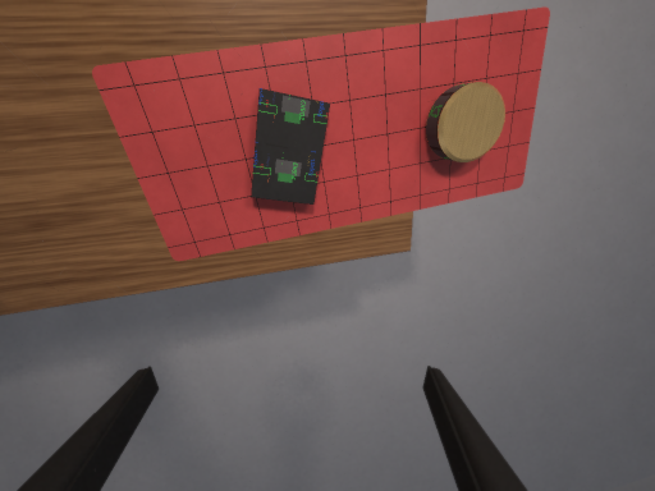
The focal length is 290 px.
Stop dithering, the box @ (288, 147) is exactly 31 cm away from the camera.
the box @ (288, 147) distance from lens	31 cm
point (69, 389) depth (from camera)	145.3 cm
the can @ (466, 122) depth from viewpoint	32.7 cm
